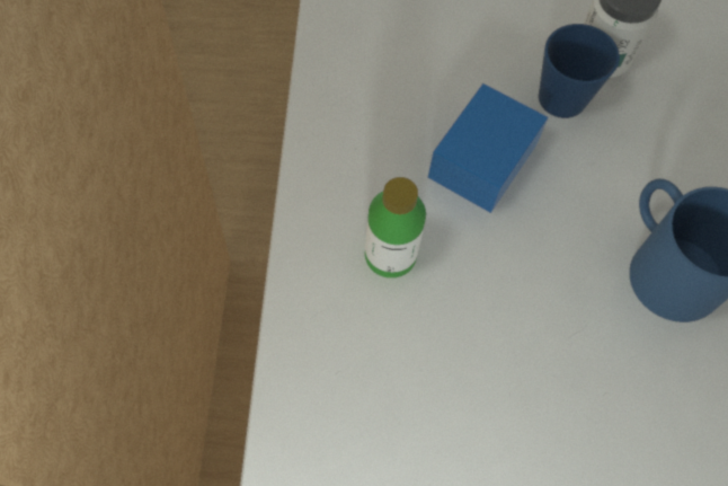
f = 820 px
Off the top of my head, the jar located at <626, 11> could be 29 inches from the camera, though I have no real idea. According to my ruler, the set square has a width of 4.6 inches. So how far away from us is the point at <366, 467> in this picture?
About 28.5 inches

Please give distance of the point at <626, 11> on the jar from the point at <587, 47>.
About 2.2 inches

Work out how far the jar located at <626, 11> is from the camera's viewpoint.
About 32.7 inches

